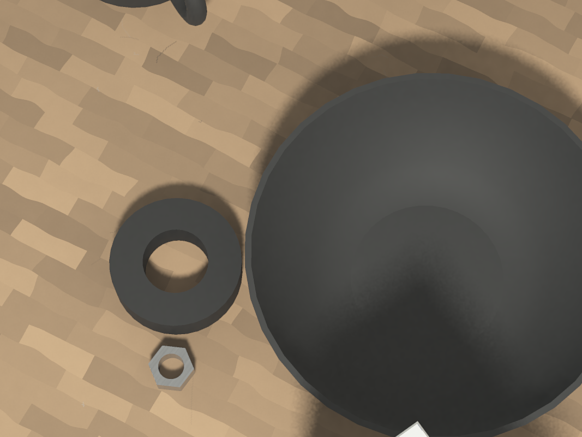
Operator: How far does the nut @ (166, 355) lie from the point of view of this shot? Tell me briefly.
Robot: Roughly 75cm.
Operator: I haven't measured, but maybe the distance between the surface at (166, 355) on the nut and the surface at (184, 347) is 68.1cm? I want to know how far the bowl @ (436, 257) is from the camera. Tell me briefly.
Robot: 77cm from the camera.
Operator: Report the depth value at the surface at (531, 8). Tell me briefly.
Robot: I'd estimate 81.5cm.
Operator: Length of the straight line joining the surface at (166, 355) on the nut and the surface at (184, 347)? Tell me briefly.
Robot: About 1.3cm.
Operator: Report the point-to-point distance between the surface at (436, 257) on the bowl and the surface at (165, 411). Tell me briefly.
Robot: It comes to 15.4cm.
